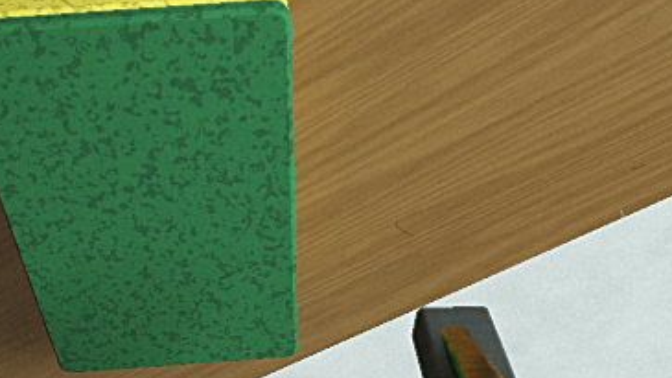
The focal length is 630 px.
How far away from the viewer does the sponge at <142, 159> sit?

5.1 in

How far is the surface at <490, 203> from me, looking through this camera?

7.4 in

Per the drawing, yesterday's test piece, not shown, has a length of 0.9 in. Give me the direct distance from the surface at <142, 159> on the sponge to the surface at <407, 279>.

4.1 in

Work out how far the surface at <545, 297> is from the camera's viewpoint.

8.7 in

